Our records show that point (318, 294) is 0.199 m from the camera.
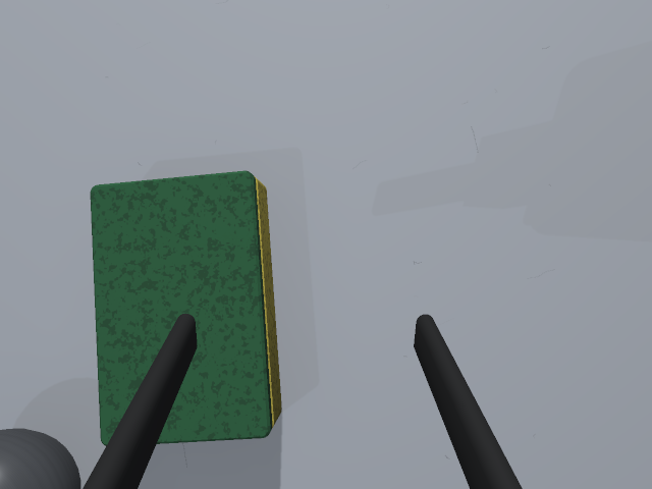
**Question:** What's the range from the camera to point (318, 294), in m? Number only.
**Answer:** 0.199

